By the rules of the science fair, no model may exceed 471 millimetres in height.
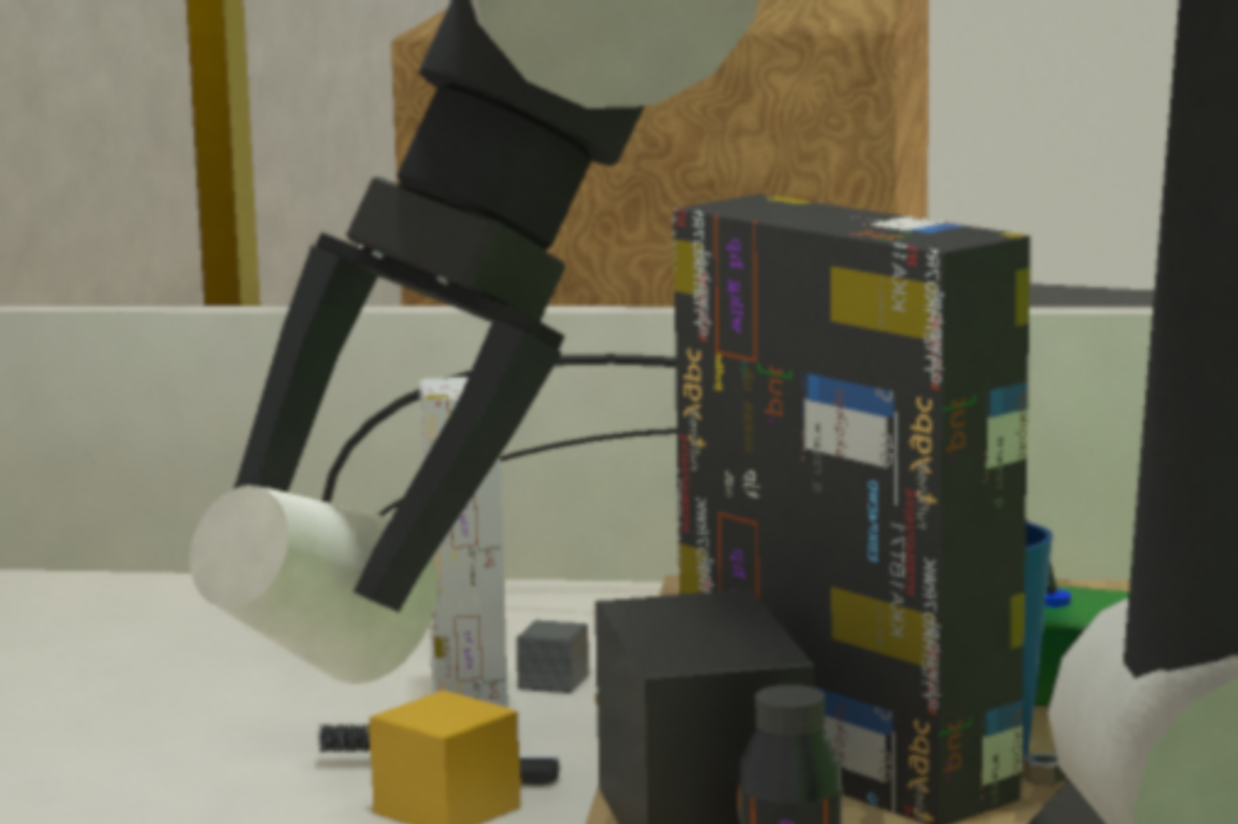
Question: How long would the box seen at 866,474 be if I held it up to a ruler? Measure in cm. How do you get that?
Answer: Distance from the camera ~ 150.1 cm
Opposite edges: (842, 794), (852, 210)
Size in the image = sqrt((852 - 842)**2 + (794 - 210)**2) = 584 px
Focal length ~ 3080 px
Physical size = distance from the camera * size in the image / focal length = 150.1 * 584 / 3080 = 28.5 cm
